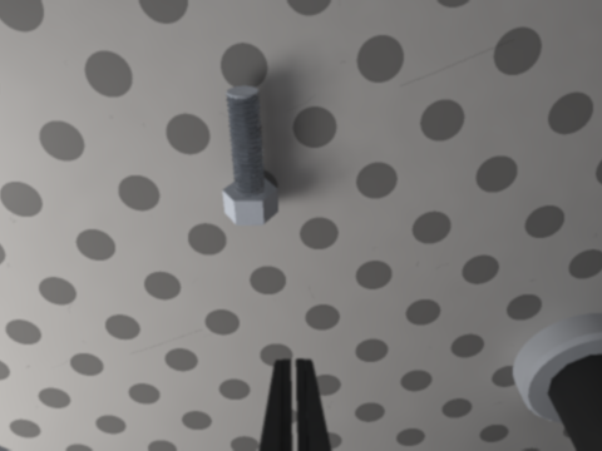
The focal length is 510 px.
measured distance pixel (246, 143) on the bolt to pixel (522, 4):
14.1 cm.
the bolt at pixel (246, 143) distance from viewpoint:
24.6 cm.
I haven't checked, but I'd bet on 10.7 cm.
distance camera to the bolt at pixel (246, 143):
24.6 cm.
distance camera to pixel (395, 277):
31.5 cm.
